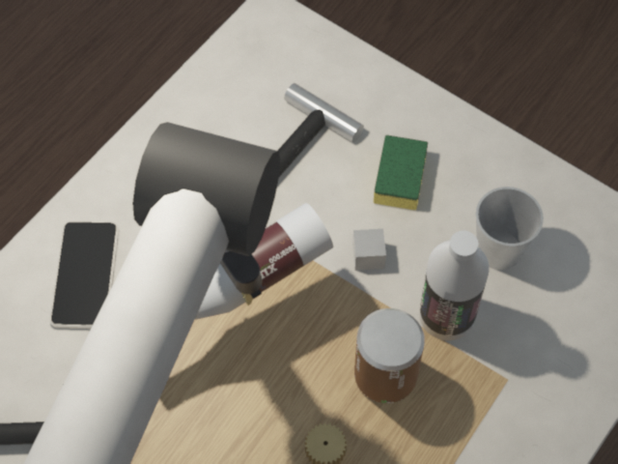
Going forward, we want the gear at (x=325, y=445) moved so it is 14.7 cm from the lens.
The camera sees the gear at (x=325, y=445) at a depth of 133.6 cm.
